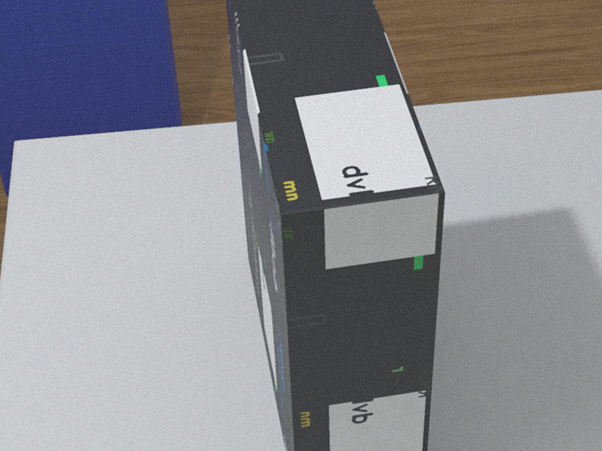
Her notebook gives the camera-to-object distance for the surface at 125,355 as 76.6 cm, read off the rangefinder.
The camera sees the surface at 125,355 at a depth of 76.6 cm.
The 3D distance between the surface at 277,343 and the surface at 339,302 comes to 9.6 cm.
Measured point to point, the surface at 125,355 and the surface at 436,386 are 19.1 cm apart.
